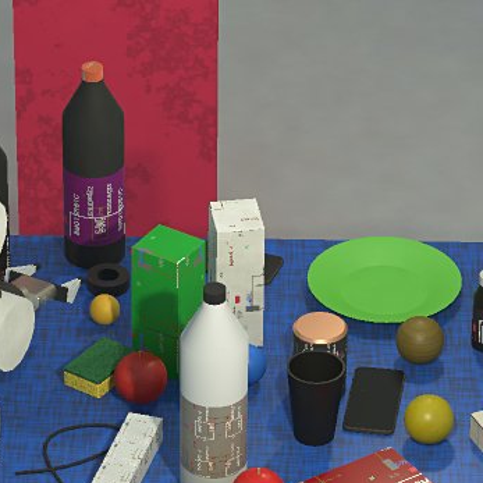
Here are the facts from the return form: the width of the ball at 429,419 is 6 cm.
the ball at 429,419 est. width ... 6 cm
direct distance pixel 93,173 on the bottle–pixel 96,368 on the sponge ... 29 cm
